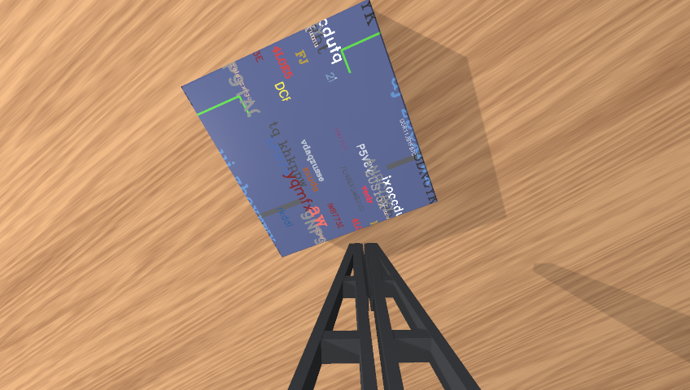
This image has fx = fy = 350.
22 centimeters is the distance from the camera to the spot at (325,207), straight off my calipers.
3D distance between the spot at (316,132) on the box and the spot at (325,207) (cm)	4.9
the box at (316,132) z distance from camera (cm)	20
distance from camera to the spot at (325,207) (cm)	22
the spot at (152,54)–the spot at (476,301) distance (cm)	32.1
